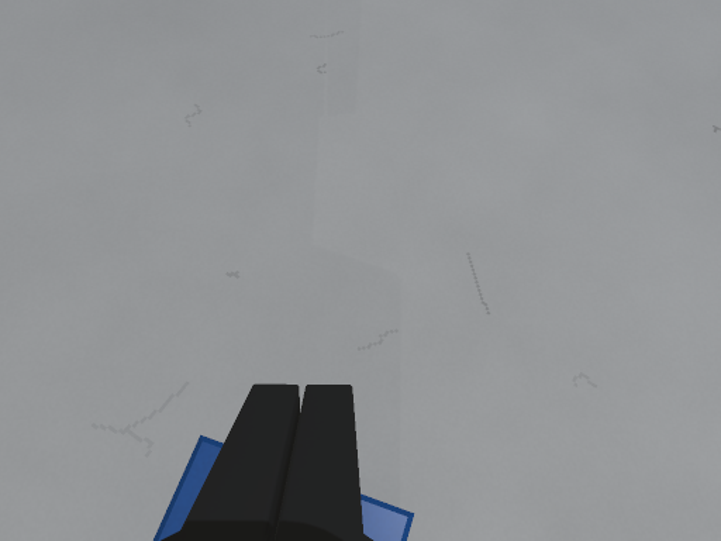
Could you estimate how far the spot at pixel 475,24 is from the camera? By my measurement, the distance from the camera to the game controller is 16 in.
Approx. 7.5 in.
